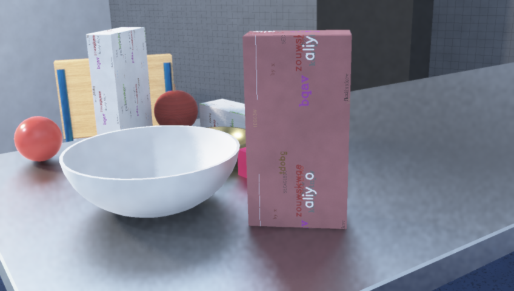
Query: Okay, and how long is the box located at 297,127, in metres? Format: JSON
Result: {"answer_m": 0.175}
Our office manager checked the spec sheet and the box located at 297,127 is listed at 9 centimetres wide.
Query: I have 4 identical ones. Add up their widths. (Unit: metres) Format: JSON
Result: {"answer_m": 0.36}
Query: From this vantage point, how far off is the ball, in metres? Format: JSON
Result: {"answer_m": 0.687}
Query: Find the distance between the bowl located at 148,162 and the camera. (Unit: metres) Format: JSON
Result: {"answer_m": 0.636}
